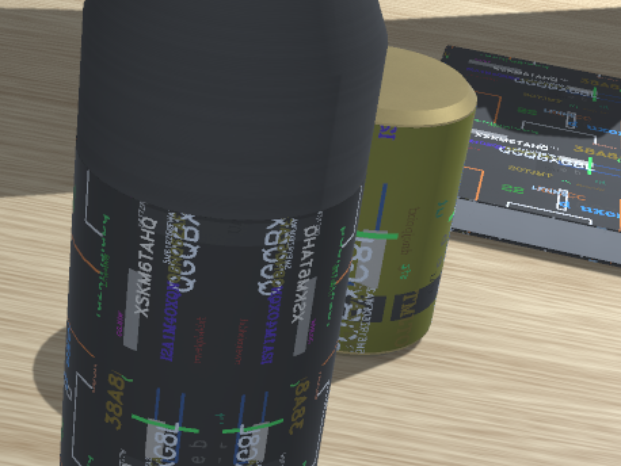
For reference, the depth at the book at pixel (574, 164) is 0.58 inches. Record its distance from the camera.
That 0.58 inches doesn't fit this picture. I'd estimate 27 inches.

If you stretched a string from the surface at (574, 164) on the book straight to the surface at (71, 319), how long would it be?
Approximately 15.5 inches.

